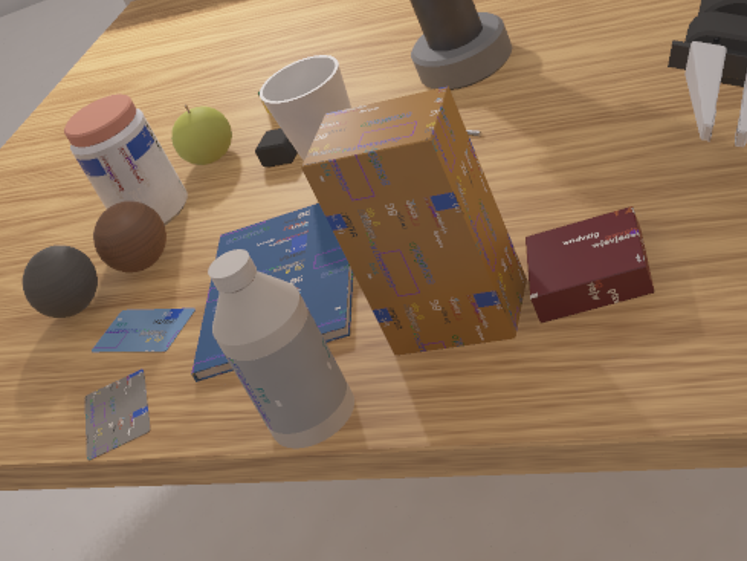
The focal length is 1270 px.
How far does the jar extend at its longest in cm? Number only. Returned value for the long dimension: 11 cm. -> 11
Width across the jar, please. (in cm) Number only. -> 7.3
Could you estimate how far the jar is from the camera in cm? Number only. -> 115.7
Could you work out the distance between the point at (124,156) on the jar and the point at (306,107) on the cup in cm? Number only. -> 18
